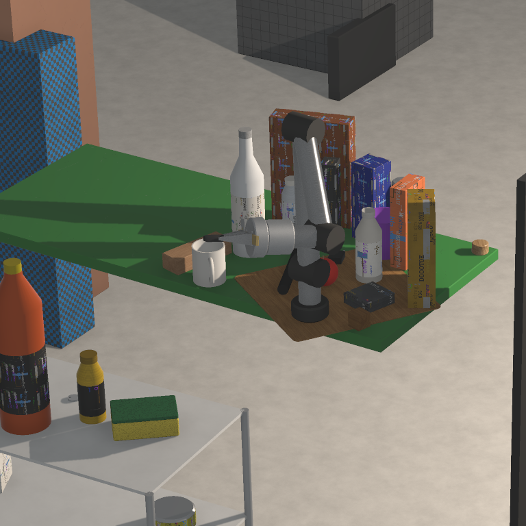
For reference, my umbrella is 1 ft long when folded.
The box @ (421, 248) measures 0.2 ft across.
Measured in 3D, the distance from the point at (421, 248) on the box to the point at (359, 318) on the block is 0.7 ft.
